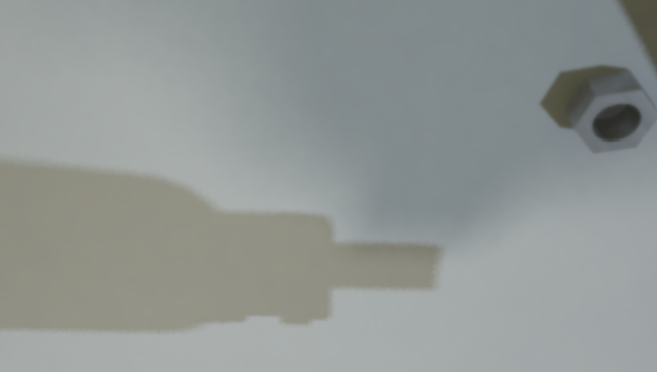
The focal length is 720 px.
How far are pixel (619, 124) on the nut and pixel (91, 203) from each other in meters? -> 0.08
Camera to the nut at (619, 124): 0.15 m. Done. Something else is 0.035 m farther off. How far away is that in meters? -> 0.185
